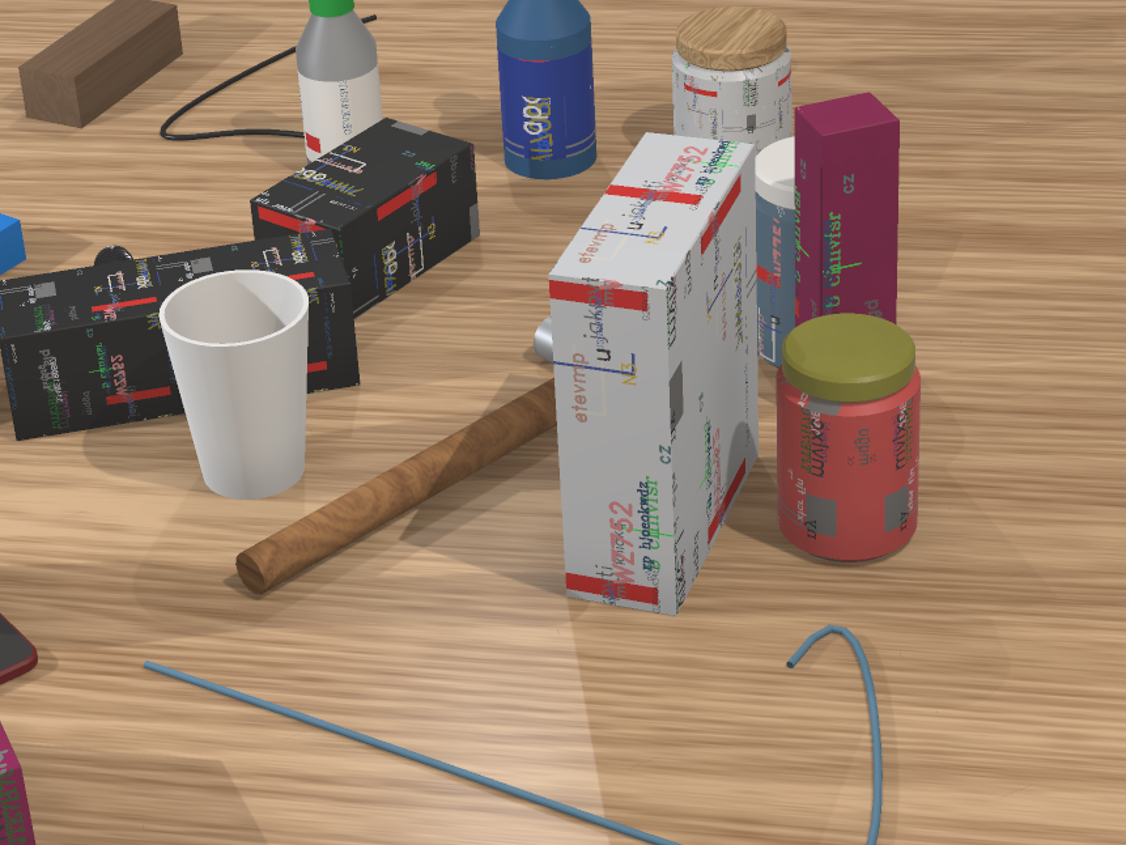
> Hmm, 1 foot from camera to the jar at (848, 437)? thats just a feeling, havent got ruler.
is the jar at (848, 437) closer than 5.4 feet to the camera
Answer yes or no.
yes
